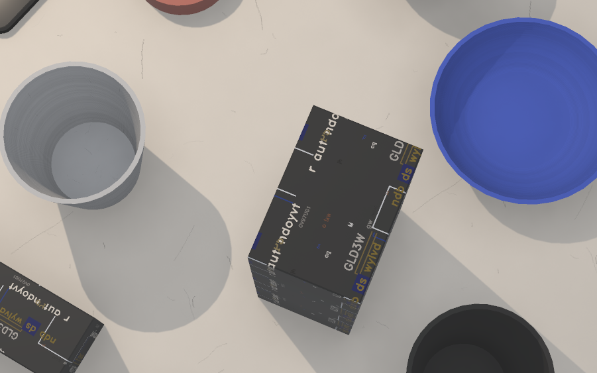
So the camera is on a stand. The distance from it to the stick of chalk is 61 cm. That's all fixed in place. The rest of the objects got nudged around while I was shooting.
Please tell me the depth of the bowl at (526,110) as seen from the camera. about 87.3 cm
